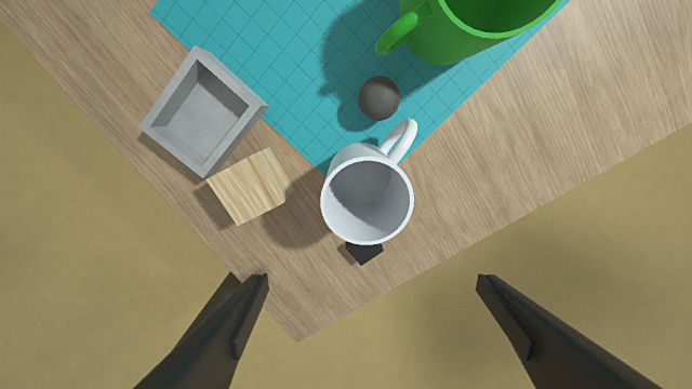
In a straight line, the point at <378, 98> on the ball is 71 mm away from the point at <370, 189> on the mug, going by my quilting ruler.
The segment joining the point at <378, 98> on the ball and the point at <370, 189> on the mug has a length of 71 mm.
